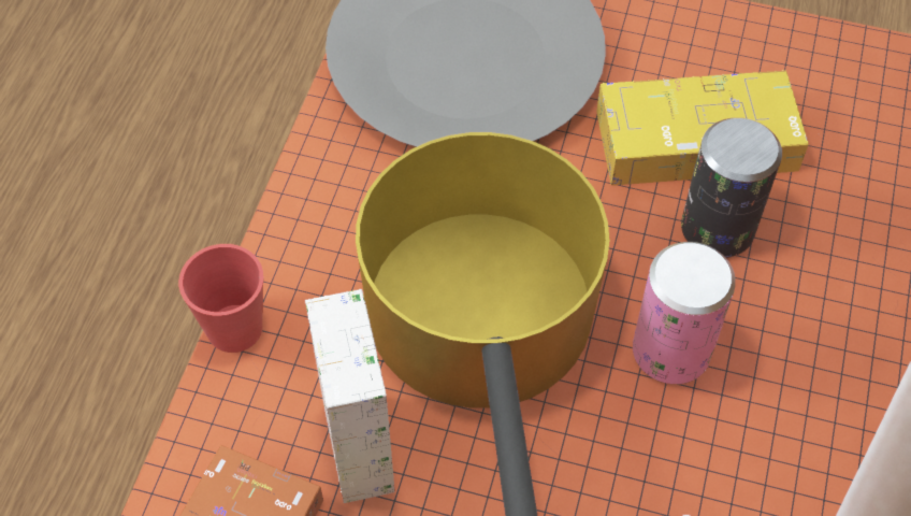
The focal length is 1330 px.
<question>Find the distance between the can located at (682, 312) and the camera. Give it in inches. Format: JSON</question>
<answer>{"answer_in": 39.5}</answer>
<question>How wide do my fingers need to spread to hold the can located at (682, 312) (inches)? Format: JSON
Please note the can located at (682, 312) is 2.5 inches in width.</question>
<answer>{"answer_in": 2.5}</answer>
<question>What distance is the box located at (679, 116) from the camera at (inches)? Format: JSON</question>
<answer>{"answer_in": 47.5}</answer>
